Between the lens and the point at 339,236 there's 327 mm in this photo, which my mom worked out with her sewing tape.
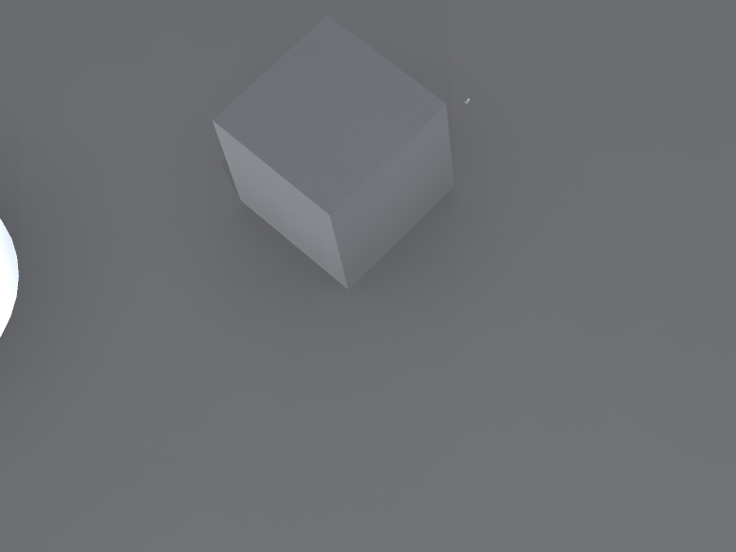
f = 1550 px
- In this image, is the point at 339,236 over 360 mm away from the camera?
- No.
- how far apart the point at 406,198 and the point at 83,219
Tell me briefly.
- Measured in 3D, the distance from the point at 406,198 to the point at 83,219 is 78 mm.
